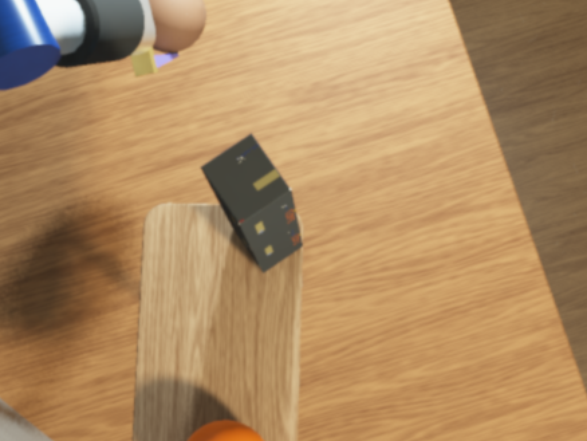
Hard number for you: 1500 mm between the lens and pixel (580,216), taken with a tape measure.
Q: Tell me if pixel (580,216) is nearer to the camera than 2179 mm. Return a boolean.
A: true
